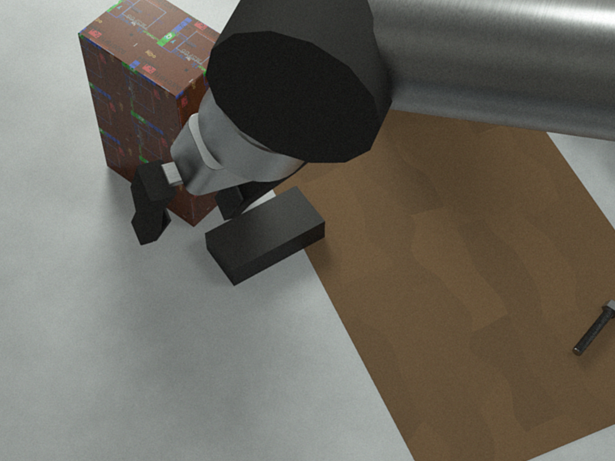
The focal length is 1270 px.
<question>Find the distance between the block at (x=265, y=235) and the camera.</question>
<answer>Approx. 100.3cm</answer>
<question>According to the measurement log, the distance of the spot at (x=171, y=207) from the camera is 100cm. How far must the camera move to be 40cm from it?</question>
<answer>60cm</answer>
